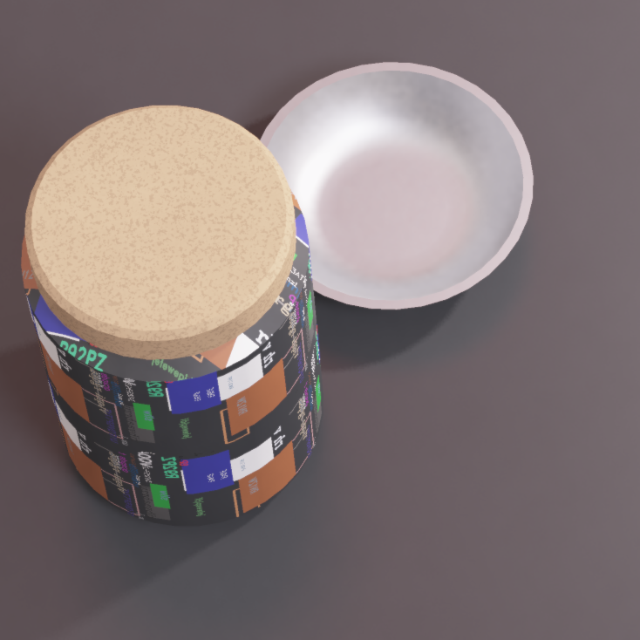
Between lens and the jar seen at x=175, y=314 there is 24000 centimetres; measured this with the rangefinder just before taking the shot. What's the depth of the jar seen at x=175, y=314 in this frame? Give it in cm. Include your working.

24000 centimetres can't be right, so I'll go by the picture.
Actual size ≈ 7.6 cm
Edge pixels: (38, 338), (313, 292)
Size in the image = √((313 - 38)² + (338 - 292)²) = 279 px
Focal length ≈ 3390 px
Distance from the camera = focal length × actual size / size in the image = 3390 × 7.6 / 279 = 92.3 cm
